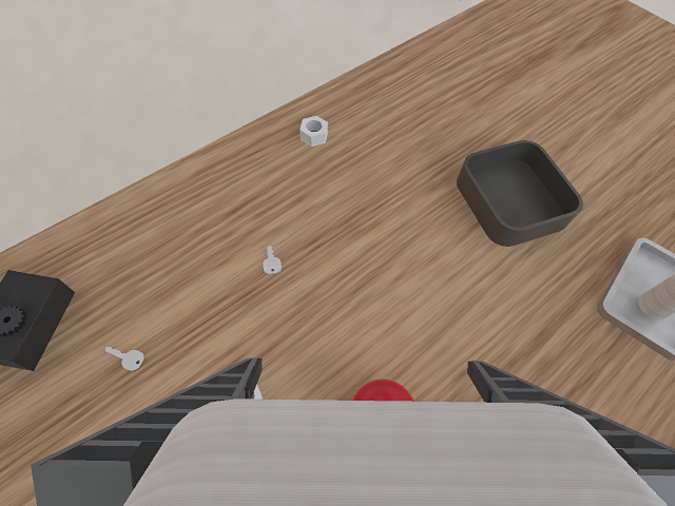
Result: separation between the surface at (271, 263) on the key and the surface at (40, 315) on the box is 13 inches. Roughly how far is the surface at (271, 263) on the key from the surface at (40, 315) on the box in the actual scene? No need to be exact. 13 inches
